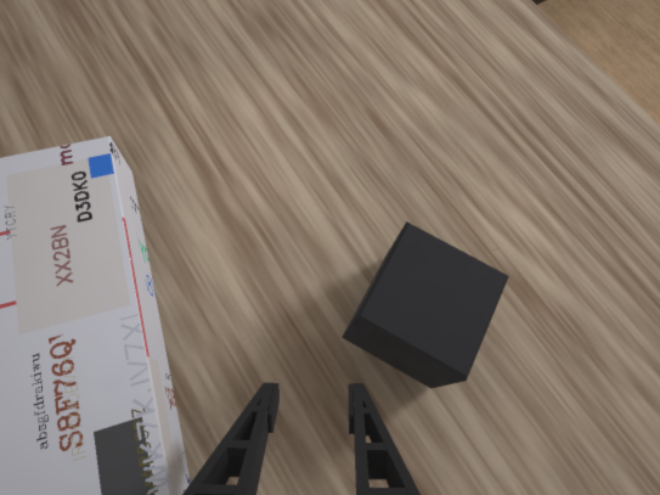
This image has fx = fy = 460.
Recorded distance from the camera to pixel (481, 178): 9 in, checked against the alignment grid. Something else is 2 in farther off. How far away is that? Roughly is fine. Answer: 11 in
